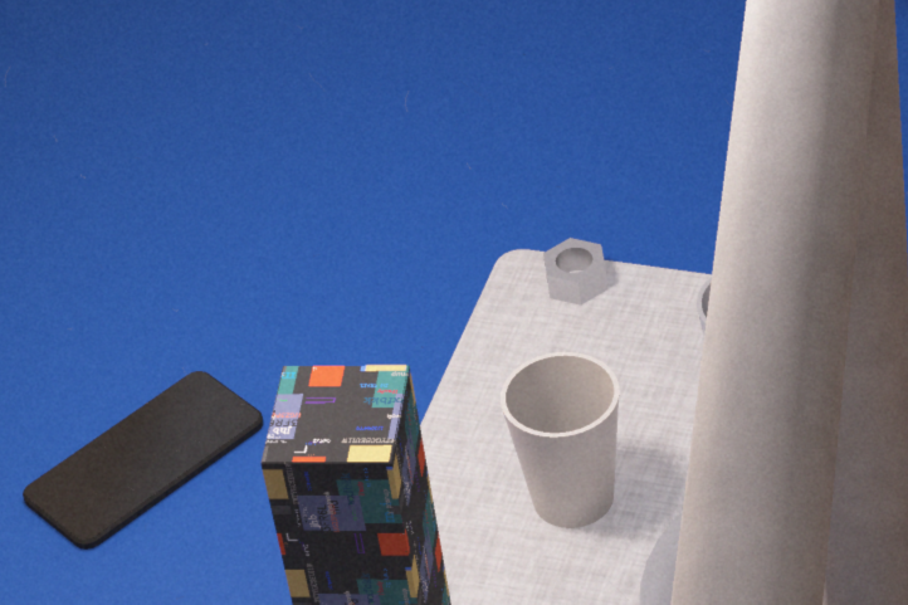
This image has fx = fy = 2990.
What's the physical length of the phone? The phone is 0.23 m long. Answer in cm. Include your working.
Physical size ≈ 23.0 cm (your figure)
Answer: 23.0 cm
